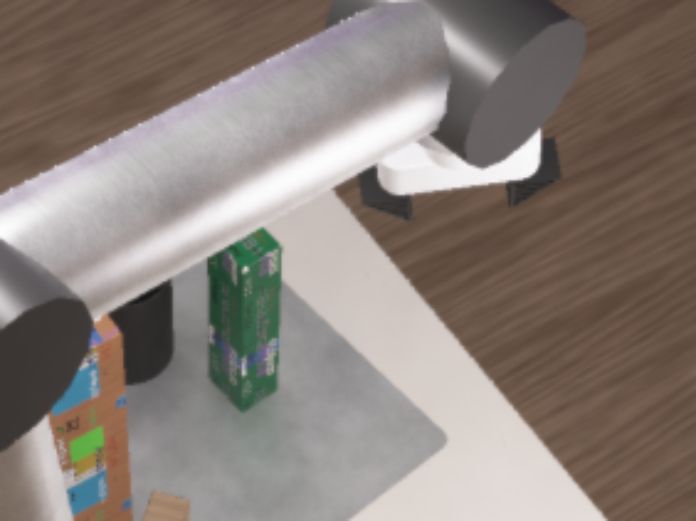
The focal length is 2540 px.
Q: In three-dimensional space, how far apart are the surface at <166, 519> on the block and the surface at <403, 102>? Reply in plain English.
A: About 61 cm, straight-line.
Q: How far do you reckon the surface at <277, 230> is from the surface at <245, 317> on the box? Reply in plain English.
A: Roughly 23 cm.
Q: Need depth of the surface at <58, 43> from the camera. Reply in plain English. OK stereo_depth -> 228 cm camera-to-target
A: It's 228 cm away.
